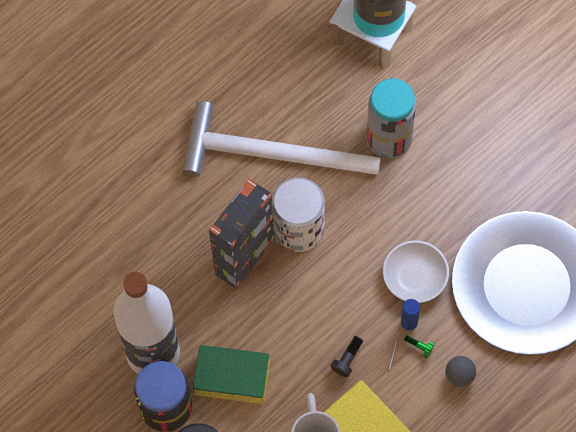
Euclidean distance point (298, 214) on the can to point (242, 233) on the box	0.1 m
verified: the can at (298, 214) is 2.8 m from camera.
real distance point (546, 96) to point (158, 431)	0.7 m
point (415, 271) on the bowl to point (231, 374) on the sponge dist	0.3 m
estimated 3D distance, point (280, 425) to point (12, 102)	0.6 m
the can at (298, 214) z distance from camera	2.8 m
